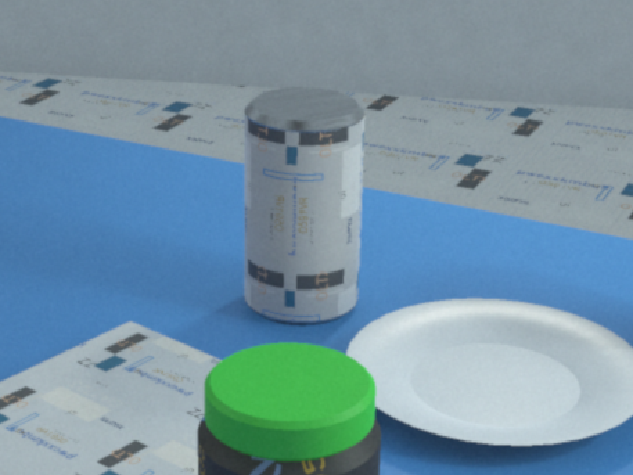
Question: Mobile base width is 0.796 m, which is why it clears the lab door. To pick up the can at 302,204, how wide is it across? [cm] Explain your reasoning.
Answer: Distance from the camera: about 81.0 cm
Edges: (245, 206), (360, 206)
Span in pixels = 360 - 245 = 115 px
Focal length: about 1460 px
True span = distance from the camera * span in pixels / focal length = 81.0 * 115 / 1460 = 6.4 cm
